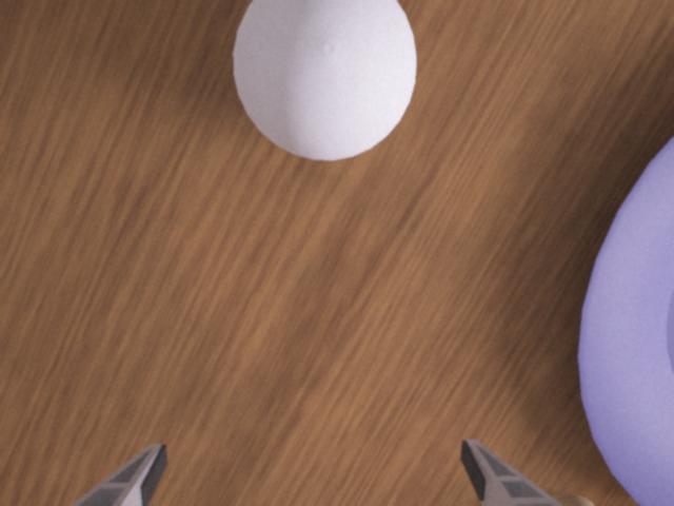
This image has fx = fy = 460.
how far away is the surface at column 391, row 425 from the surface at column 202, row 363 8.7 cm
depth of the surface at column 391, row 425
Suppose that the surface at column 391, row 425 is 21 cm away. 21 cm
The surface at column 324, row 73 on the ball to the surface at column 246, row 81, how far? 2.5 cm
